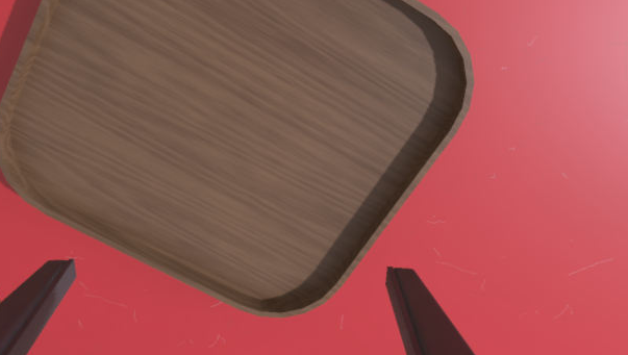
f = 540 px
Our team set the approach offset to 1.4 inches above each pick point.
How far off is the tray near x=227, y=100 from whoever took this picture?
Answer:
Close to 8.6 inches.
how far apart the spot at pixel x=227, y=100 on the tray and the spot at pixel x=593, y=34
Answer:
Straight line: 5.7 inches.
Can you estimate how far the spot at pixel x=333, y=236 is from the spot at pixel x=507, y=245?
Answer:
Approximately 3.1 inches.
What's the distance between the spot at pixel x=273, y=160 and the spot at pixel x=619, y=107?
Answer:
Just about 5.6 inches.
